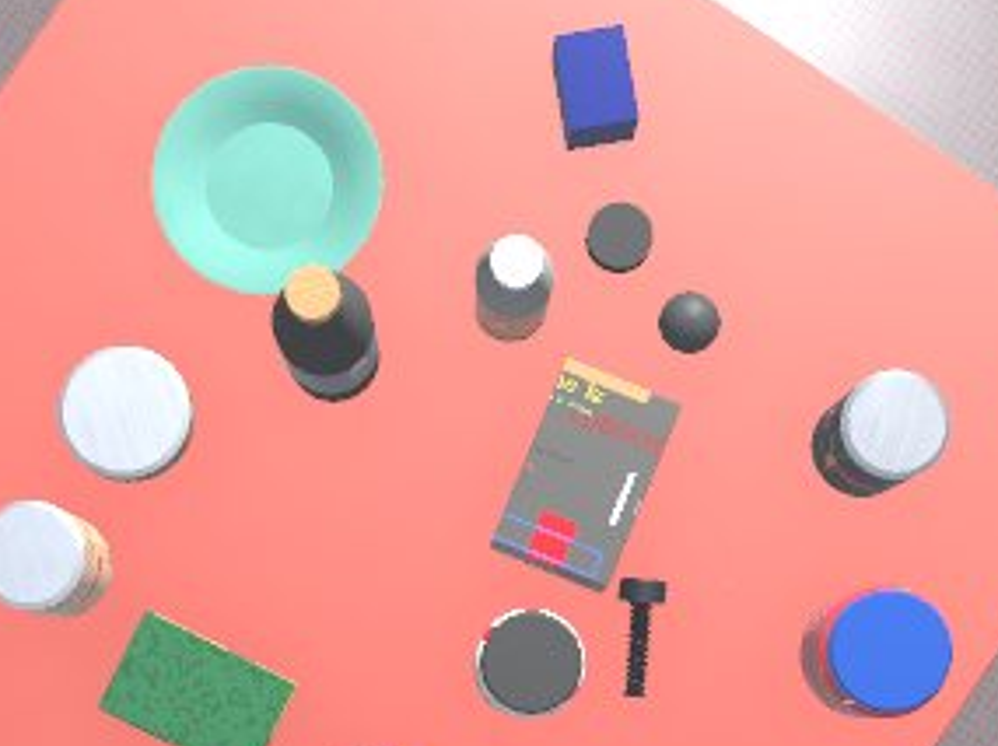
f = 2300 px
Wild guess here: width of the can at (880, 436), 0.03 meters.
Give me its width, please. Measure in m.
That'd be about 0.06 meters.
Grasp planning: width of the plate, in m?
Somewhere near 0.15 meters.
